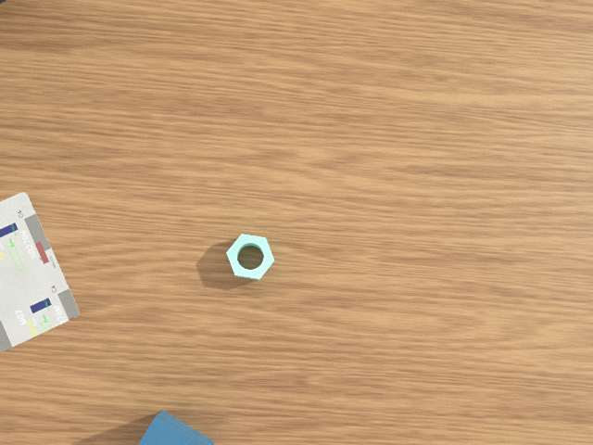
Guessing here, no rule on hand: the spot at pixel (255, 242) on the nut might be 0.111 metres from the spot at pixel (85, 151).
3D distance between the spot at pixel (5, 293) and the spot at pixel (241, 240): 0.149 metres
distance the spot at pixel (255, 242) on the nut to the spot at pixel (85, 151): 0.124 metres
